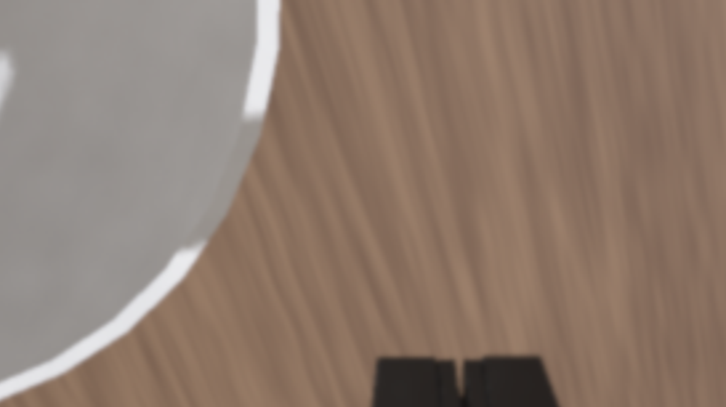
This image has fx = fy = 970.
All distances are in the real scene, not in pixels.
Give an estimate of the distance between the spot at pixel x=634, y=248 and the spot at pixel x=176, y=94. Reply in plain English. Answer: Estimated: 12.9 cm.
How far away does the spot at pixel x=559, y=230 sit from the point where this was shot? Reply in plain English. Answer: 24.8 cm from the camera.
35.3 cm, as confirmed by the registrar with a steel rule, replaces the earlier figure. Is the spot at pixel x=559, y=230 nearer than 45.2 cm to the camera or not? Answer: yes
